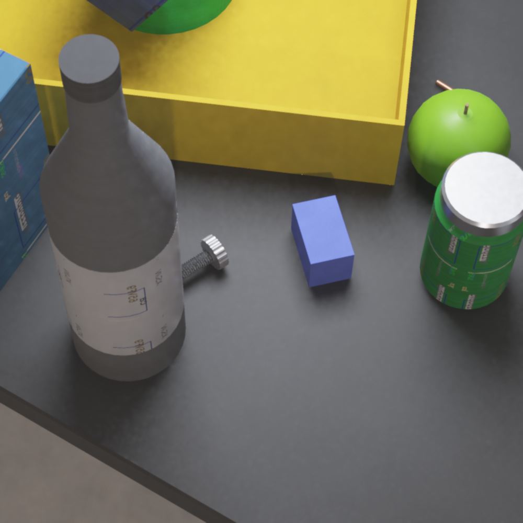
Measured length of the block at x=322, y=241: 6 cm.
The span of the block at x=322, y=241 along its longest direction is 6 cm.
